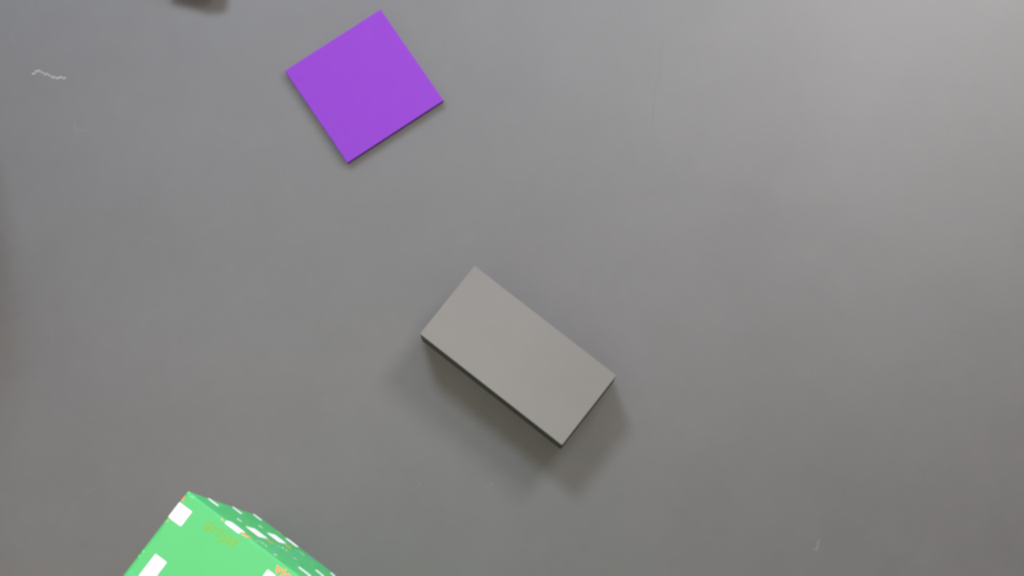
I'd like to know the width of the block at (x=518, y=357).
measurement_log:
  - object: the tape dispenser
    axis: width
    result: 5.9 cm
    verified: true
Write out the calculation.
Depth ≈ 71.1 cm
Edge pixels: (489, 393), (545, 320)
Size in pixels = √((545 − 489)² + (393 − 320)²) = 92 px
Focal length ≈ 1780 px
Physical size = depth × size in pixels ÷ focal length = 71.1 × 92 ÷ 1780 = 3.7 cm
